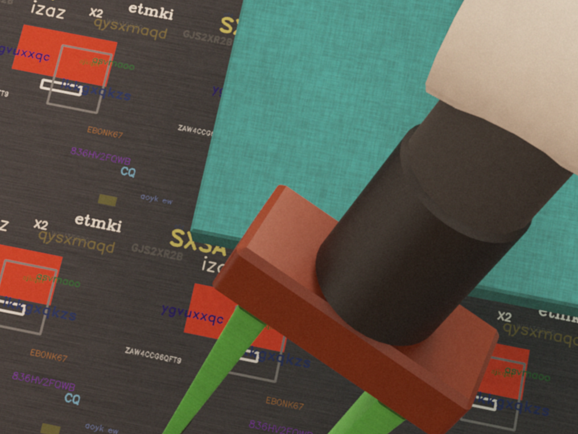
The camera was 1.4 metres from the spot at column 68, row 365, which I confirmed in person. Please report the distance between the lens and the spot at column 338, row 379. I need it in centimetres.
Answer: 139.7
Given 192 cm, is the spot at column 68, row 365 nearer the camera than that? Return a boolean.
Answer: True
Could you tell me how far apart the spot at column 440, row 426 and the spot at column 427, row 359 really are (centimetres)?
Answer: 2.4
